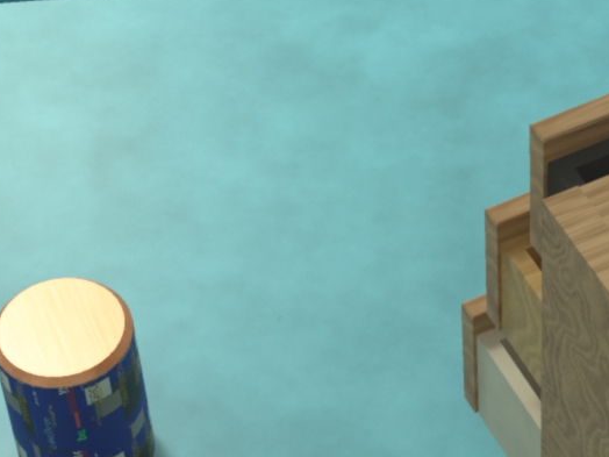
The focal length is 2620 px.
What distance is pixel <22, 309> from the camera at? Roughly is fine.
Roughly 137 centimeters
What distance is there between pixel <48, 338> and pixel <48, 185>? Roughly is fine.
Roughly 24 centimeters
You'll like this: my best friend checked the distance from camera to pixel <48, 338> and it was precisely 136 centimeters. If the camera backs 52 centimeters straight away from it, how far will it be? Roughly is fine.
188 centimeters
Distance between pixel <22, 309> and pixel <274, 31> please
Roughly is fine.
Roughly 36 centimeters
